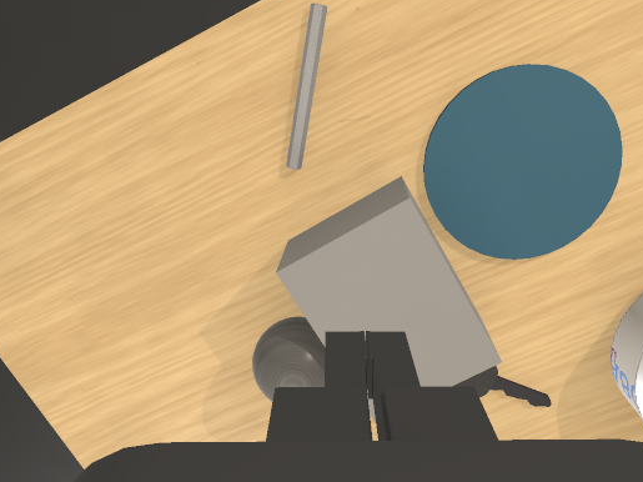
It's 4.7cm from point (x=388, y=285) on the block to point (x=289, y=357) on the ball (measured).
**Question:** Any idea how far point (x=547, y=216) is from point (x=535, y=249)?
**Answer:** about 1.4cm

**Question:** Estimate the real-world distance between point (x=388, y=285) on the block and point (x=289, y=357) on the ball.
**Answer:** 4.7cm

